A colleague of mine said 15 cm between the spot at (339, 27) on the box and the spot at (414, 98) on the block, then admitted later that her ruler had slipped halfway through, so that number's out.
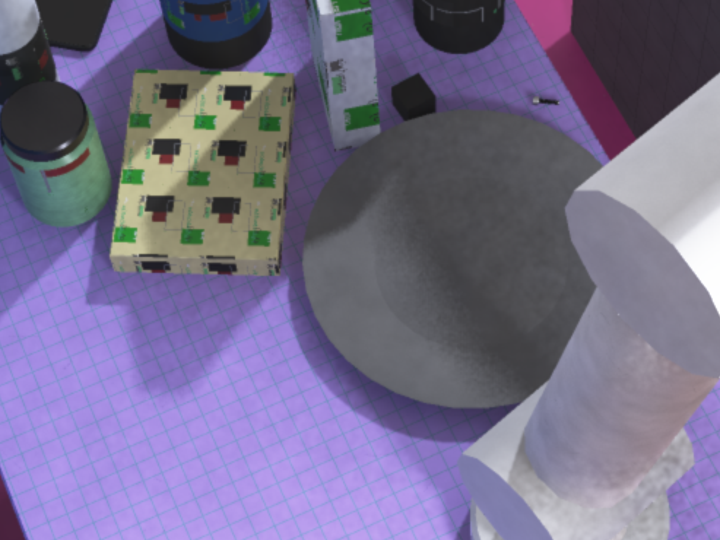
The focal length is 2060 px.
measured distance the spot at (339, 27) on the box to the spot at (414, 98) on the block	15.9 cm
